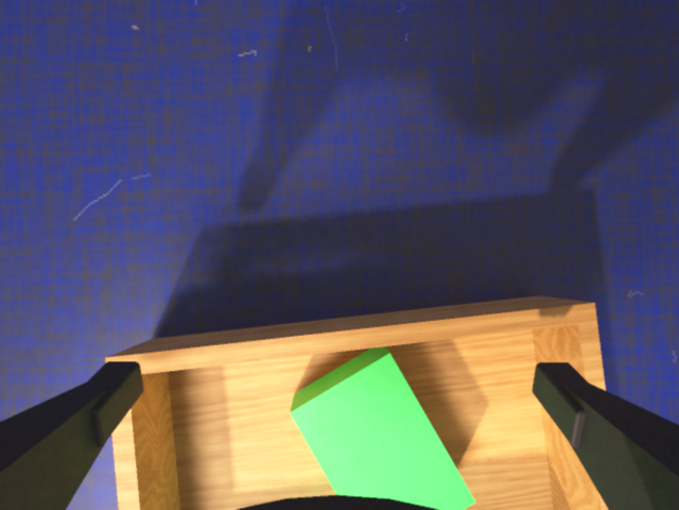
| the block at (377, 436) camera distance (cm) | 14 |
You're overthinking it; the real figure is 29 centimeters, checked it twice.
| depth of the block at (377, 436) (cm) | 29 |
